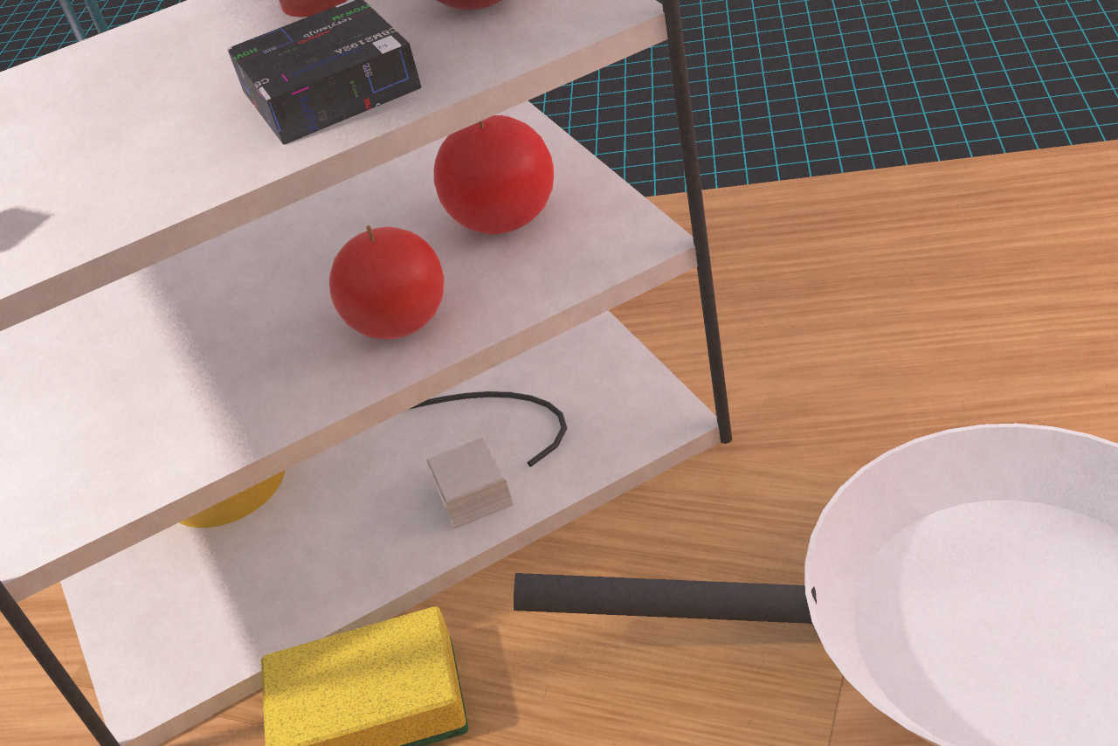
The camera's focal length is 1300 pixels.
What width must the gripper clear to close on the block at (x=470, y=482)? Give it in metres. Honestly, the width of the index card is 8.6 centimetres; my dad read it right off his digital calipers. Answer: roughly 0.043 m
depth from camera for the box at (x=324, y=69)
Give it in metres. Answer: About 0.649 m.
